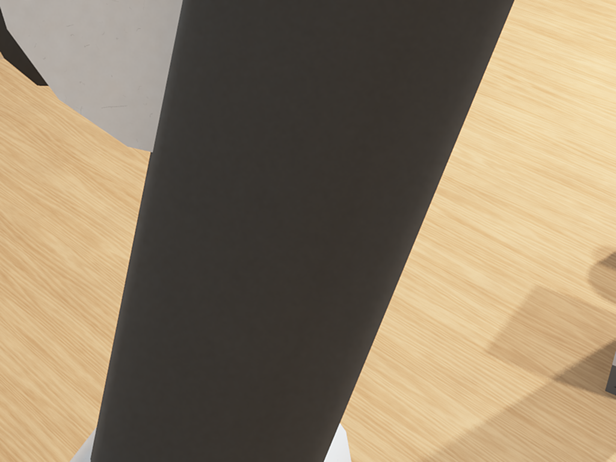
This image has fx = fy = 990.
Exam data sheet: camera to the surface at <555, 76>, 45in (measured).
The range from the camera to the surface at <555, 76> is 45in.
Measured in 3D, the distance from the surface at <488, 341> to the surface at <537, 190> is 9.4in.
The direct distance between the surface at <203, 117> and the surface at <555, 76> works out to 38.3in.
